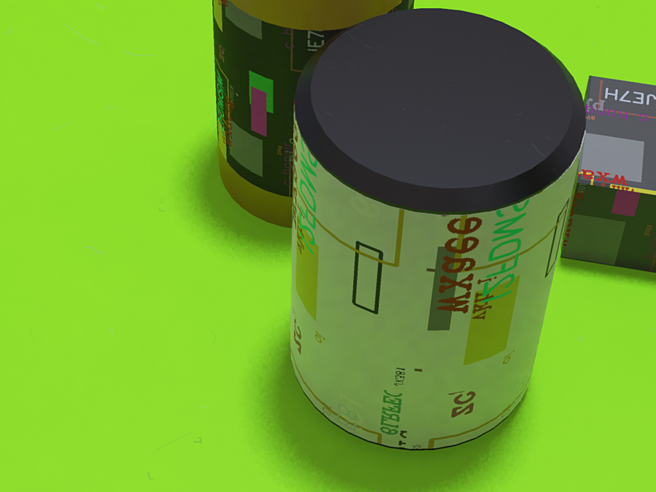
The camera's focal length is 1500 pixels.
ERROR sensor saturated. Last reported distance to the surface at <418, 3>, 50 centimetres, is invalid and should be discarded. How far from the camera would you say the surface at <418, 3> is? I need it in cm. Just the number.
56.9
